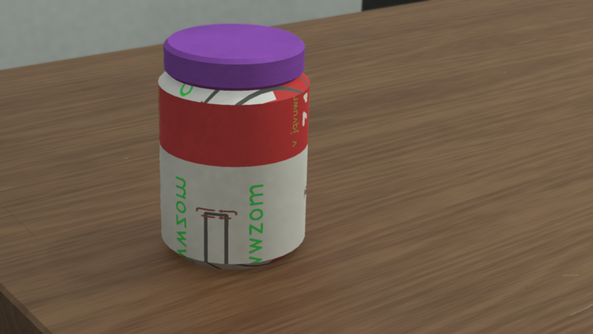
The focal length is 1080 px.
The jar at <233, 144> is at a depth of 49cm.
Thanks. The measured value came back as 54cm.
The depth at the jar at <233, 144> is 54cm.
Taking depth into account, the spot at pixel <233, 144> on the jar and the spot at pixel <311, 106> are 29cm apart.
